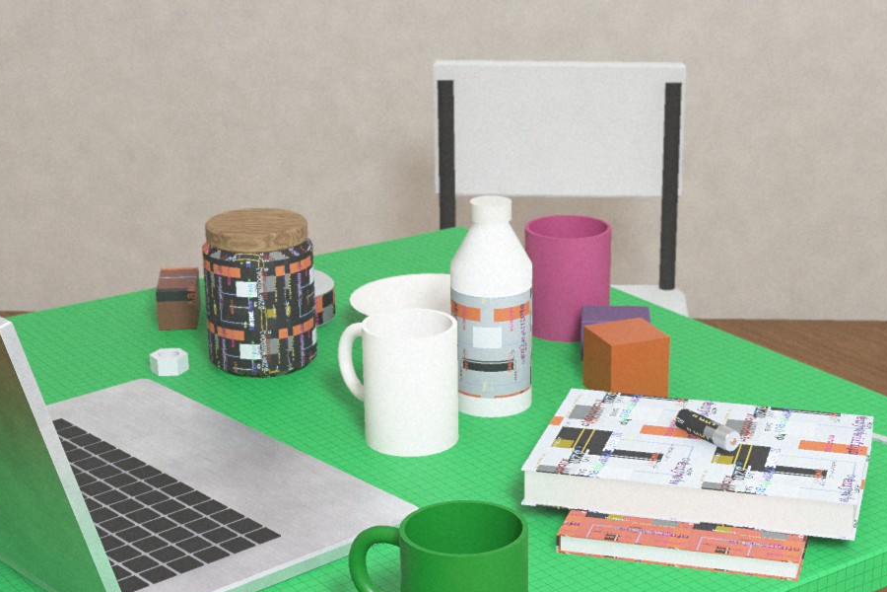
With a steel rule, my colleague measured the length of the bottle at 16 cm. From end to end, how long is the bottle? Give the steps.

Real span ≈ 16.0 cm, as given
No estimate is needed, so the answer is 16.0 cm.
